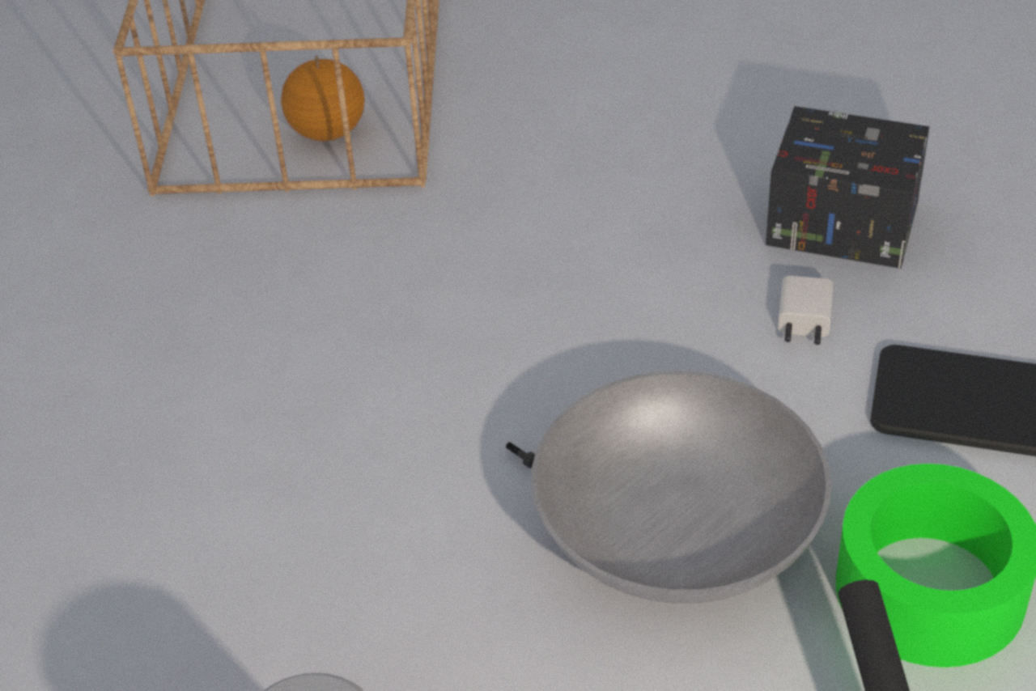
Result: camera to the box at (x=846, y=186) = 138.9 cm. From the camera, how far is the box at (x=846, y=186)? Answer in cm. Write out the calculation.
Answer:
Distance from the camera ≈ 138.9 cm, as given
No estimate is needed, so the answer is 138.9 cm.
